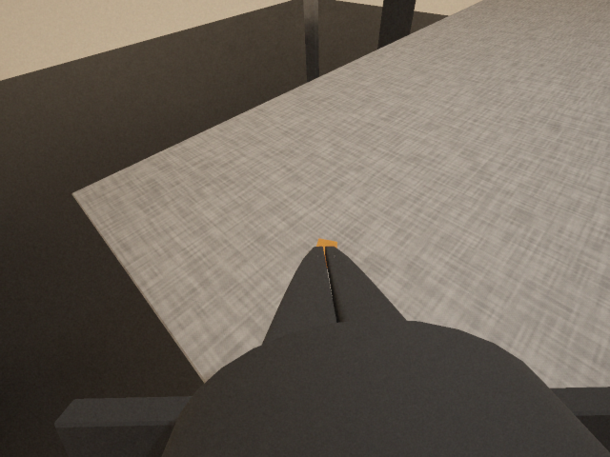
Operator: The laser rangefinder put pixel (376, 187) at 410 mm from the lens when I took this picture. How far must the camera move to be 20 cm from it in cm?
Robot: 21 cm
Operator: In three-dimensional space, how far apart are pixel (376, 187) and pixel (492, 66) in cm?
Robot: 53.9 cm
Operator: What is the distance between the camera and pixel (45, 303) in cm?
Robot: 121.5 cm
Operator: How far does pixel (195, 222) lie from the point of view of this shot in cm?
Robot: 38.2 cm
